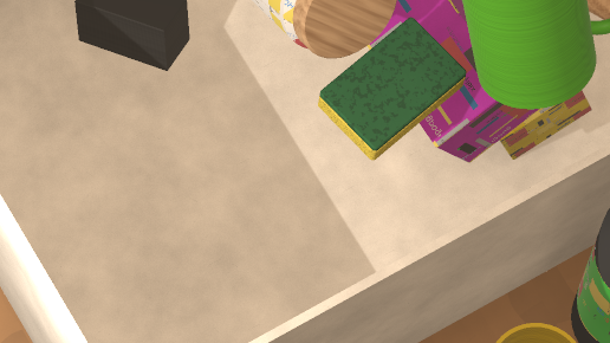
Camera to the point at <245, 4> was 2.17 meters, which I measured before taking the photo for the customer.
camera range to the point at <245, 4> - 2.17 meters
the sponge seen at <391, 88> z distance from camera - 2 meters
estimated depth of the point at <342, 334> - 1.98 meters
